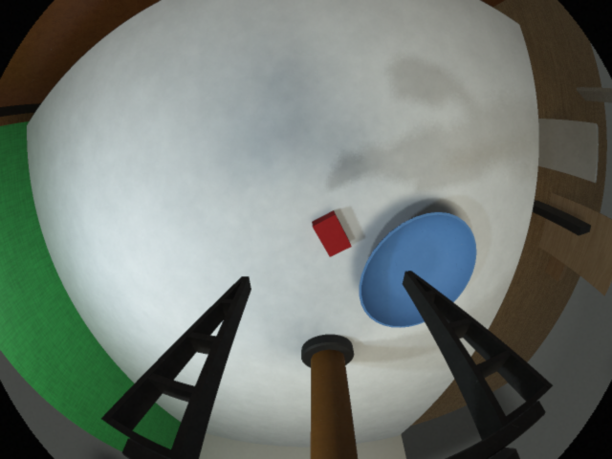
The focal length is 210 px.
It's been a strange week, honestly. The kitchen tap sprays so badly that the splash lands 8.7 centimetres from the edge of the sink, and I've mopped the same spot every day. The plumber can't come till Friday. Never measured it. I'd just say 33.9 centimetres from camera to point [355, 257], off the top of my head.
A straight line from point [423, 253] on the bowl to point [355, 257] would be 9.5 centimetres long.
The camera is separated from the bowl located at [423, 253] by 25.2 centimetres.
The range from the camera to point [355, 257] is 25.9 centimetres.
